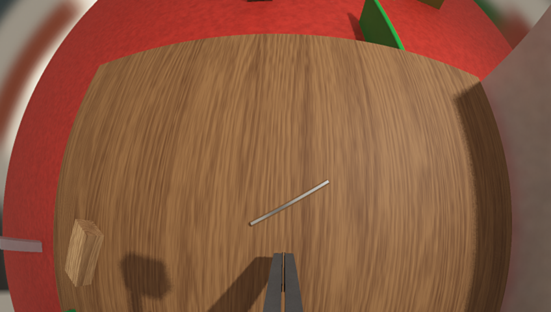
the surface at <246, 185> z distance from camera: 179 mm
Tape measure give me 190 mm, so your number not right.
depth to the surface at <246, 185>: 190 mm
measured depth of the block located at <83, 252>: 140 mm
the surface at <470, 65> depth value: 1129 mm
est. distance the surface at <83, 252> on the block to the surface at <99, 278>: 51 mm
